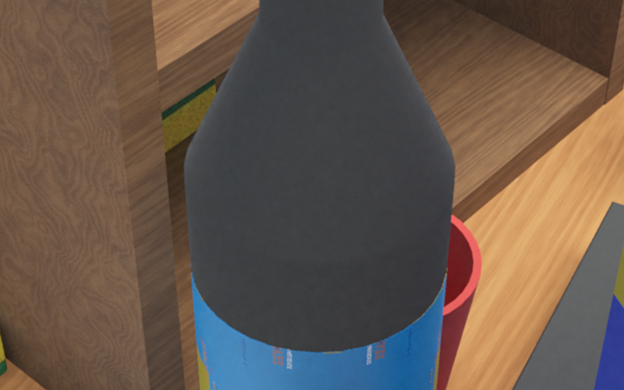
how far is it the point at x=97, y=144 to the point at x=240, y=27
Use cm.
5.8 cm
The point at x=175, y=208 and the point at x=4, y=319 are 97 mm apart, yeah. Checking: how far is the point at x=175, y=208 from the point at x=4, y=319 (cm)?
9.7 cm
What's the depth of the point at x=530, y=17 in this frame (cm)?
73.3 cm
